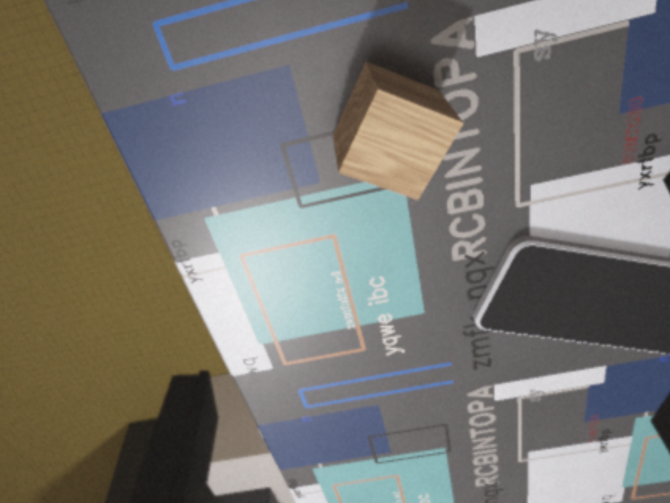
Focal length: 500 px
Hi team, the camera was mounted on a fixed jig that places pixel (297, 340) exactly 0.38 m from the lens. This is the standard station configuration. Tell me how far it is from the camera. 0.38 m
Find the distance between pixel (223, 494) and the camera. 1.489 m
